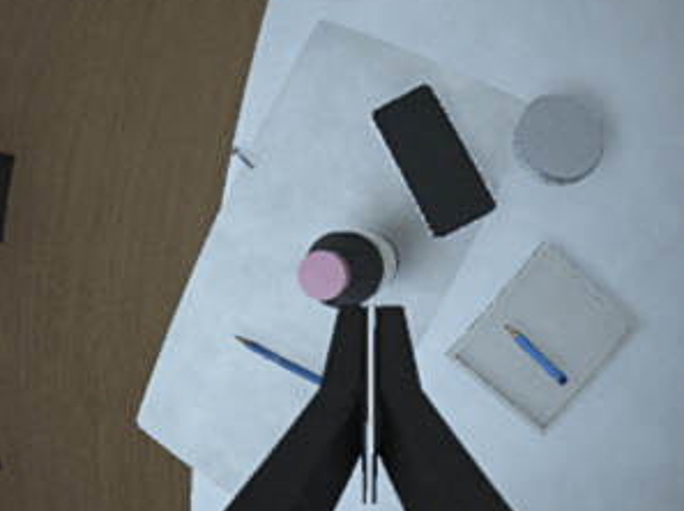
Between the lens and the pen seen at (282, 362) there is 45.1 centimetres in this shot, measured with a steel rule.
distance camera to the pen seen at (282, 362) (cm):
45.1
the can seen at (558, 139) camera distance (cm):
35.2
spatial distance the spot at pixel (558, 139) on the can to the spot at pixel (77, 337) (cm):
184.1
